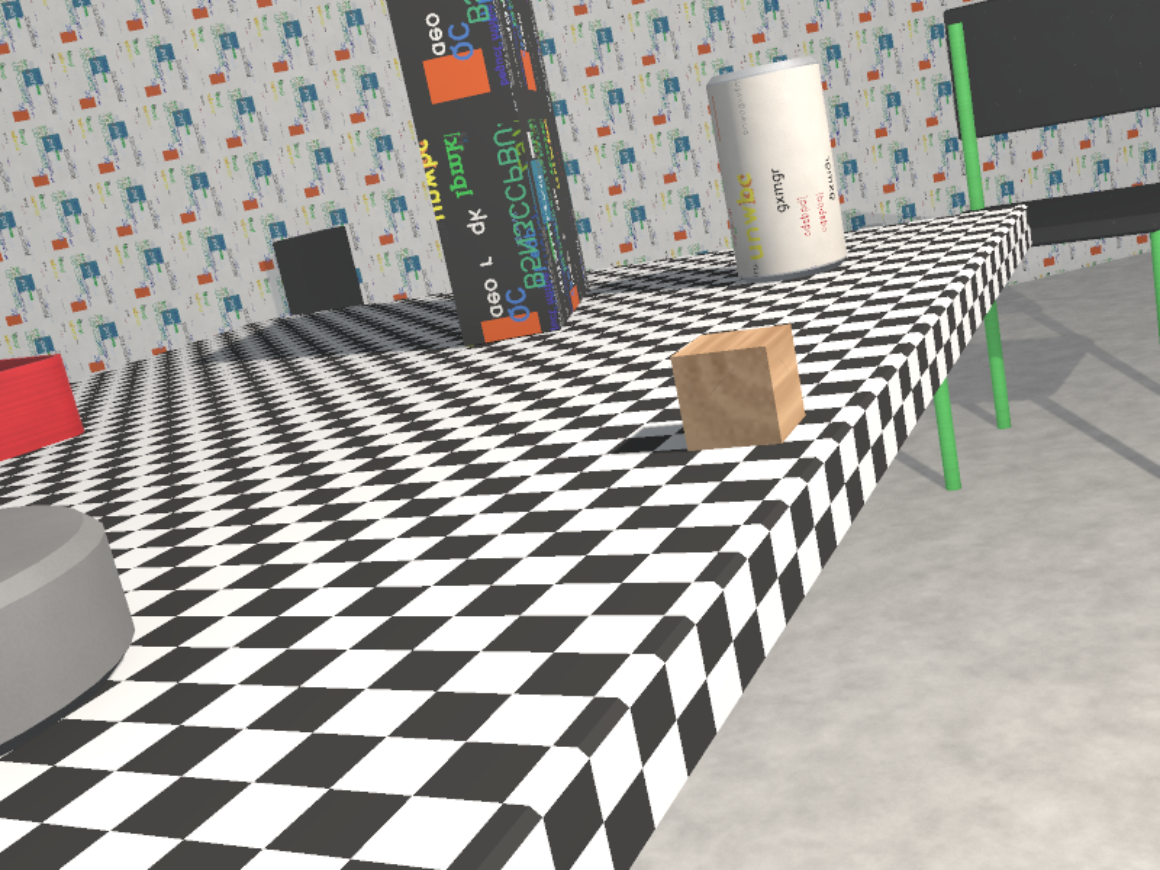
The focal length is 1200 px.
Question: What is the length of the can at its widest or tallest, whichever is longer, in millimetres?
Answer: roughly 121 millimetres

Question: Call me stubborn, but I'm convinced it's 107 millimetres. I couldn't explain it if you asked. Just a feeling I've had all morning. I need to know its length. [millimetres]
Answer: roughly 121 millimetres

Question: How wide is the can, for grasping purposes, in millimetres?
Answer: roughly 64 millimetres

